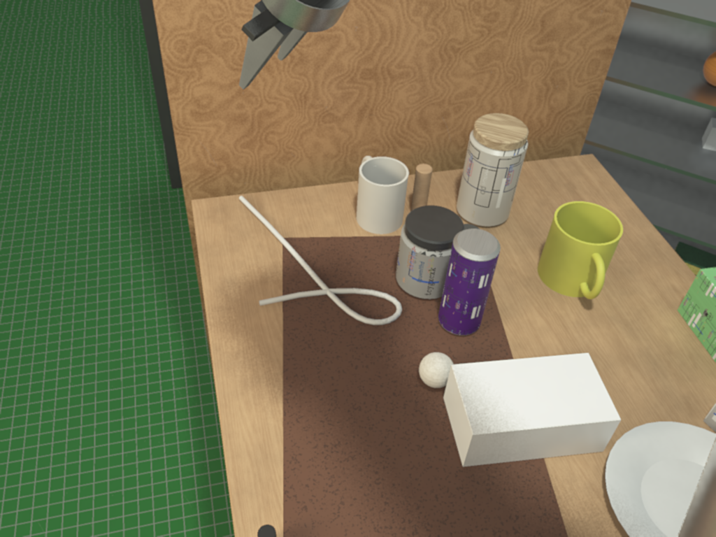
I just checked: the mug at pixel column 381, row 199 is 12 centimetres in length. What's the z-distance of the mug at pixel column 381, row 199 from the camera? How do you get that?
Real size = 12.0 cm (as stated)
Edges: (378, 233), (385, 157)
Apparent size = √((385 − 378)² + (233 − 157)²) = 76 px
Focal length ≈ 680 px
Distance = focal length × real size ÷ apparent size = 680 × 12.0 ÷ 76 = 107.4 cm
